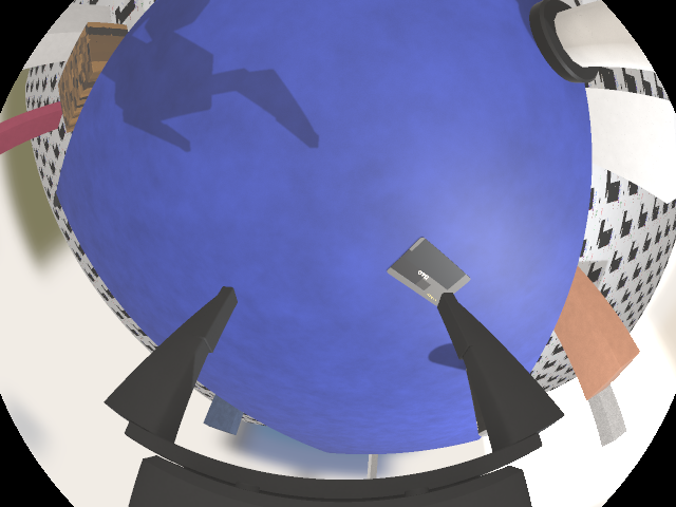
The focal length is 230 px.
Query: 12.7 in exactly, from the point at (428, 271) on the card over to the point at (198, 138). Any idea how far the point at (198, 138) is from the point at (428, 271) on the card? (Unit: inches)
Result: 12.7 in.
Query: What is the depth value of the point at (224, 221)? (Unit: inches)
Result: 10.4 in.
